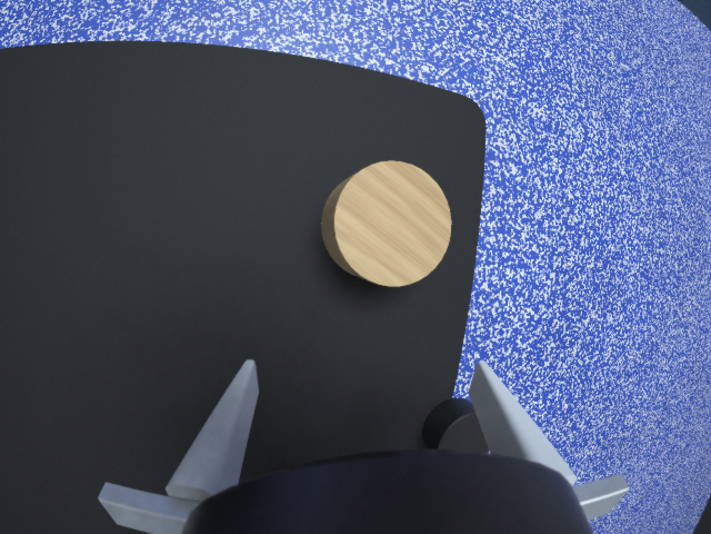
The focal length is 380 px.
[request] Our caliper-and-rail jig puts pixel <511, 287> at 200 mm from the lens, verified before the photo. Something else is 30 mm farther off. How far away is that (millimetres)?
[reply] That comes to 230 mm.
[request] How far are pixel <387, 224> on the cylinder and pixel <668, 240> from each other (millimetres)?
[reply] It comes to 271 mm.
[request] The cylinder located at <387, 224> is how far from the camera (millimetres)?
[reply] That's 148 mm.
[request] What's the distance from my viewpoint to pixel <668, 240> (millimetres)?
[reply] The depth is 246 mm.
